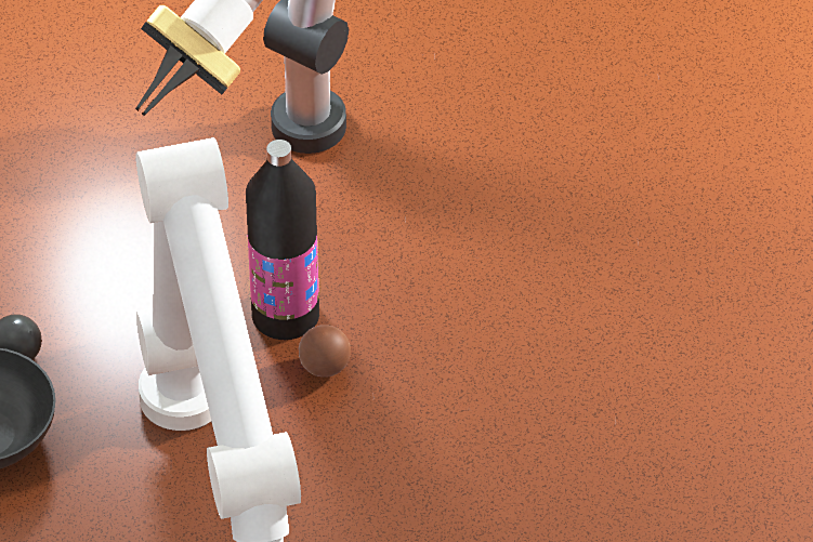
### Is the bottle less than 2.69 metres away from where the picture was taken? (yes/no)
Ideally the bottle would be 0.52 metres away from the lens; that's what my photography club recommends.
no

